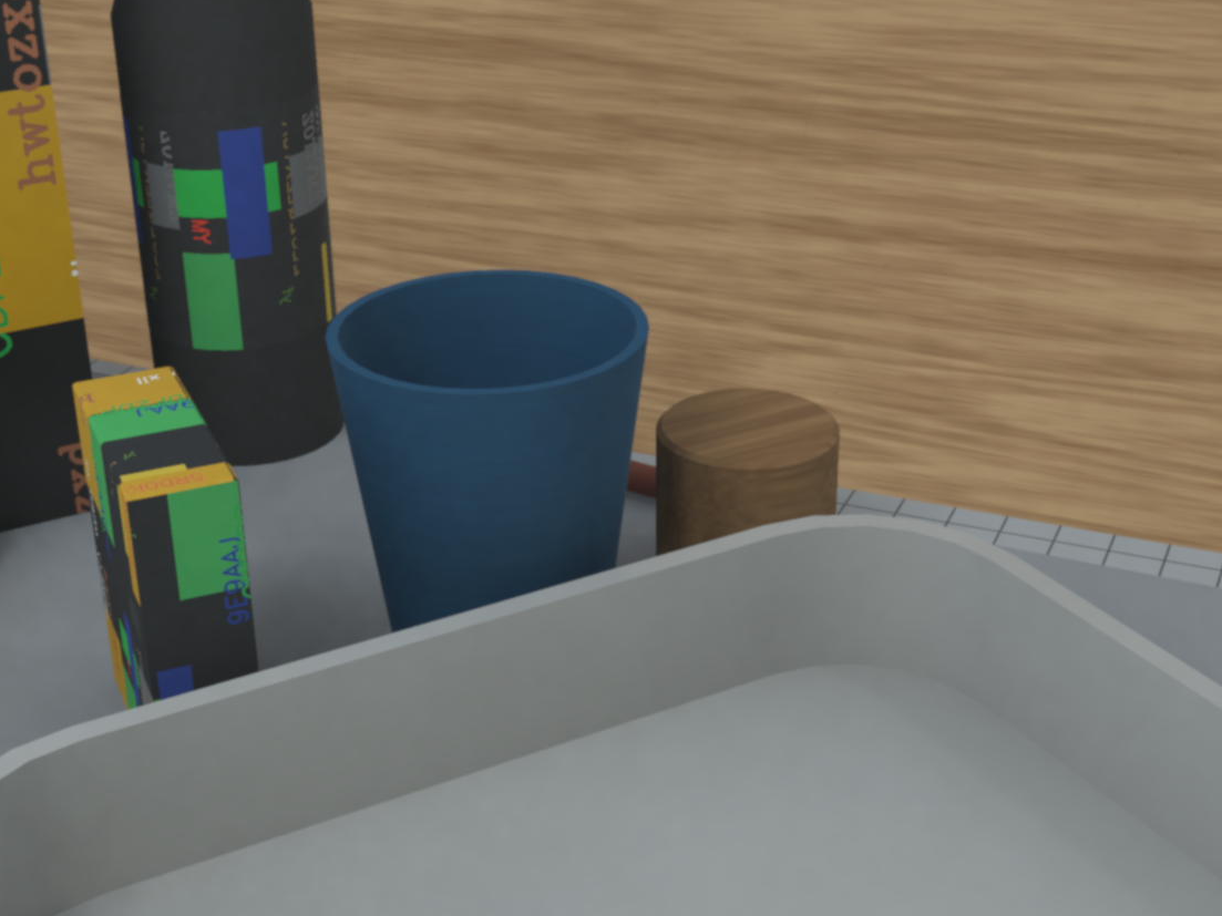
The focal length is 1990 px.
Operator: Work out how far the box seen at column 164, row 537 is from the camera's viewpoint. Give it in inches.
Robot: 17
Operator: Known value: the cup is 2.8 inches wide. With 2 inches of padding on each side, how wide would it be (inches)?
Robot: 6.8
